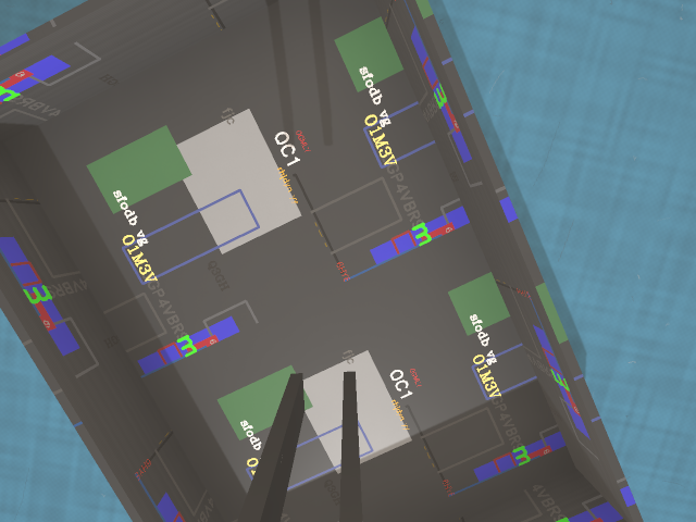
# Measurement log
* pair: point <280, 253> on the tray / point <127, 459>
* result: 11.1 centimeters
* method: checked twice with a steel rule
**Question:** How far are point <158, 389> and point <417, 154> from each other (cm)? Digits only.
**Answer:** 17.7

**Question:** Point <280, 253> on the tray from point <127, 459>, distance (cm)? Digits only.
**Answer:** 11.1

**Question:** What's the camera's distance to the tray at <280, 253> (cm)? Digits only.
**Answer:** 16.7

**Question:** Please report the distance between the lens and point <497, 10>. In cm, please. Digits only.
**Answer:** 15.8

